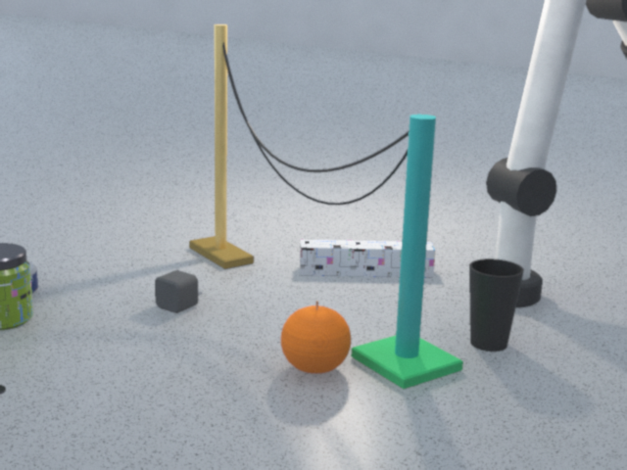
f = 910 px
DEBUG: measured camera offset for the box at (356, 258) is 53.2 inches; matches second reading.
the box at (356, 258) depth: 53.2 inches.
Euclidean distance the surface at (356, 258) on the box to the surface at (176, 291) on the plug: 11.5 inches.
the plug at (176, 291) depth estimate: 46.9 inches.
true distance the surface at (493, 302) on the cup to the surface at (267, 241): 20.1 inches.
